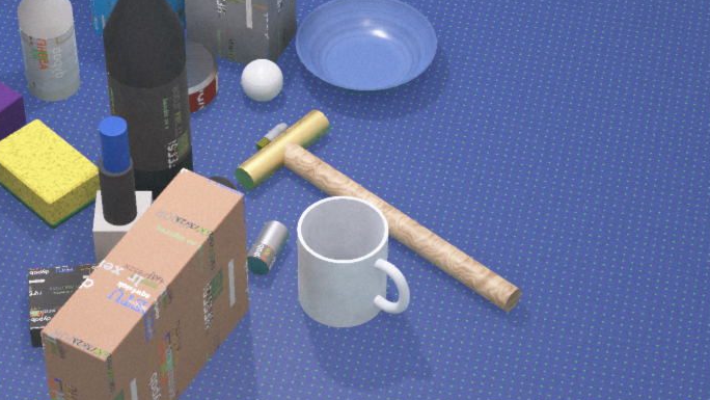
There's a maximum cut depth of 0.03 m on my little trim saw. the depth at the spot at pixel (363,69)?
2.24 m.
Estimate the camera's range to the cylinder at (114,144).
1.95 m.
